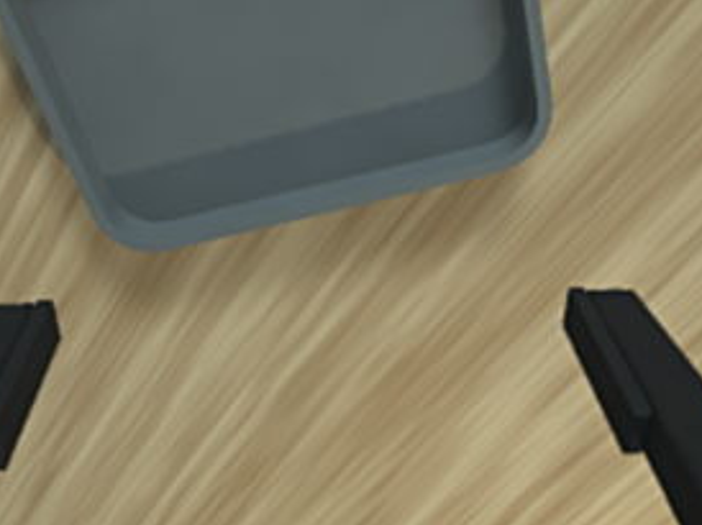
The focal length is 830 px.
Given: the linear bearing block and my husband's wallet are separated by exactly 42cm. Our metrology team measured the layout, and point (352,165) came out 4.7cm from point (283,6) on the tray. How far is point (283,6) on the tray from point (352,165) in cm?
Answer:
4.7cm
